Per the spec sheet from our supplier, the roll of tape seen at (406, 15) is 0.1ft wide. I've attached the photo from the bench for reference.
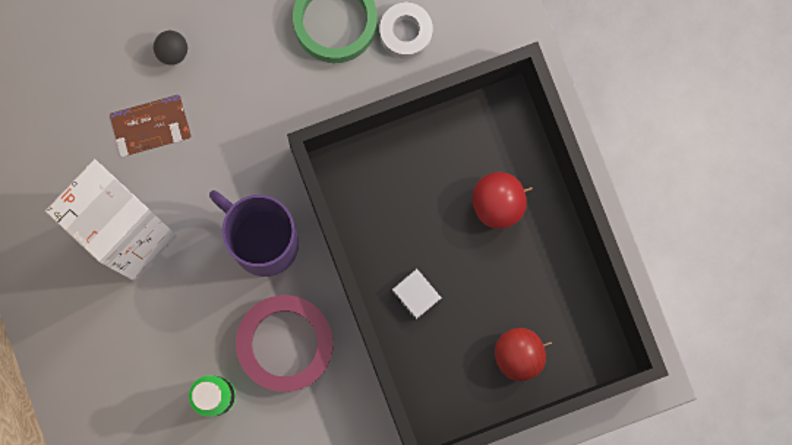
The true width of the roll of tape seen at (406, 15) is 0.1ft.
